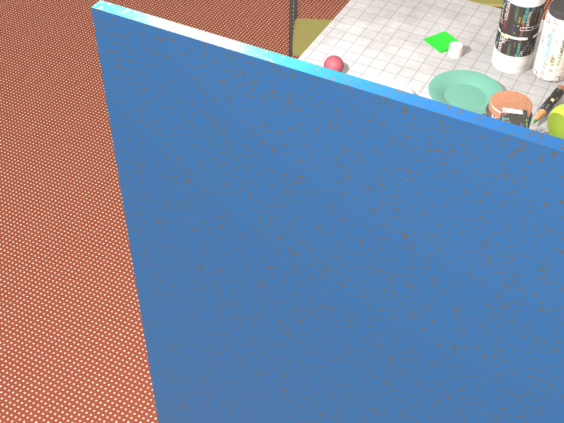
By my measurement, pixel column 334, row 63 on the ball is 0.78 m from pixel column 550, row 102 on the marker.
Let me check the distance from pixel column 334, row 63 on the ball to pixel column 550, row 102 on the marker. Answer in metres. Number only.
0.78
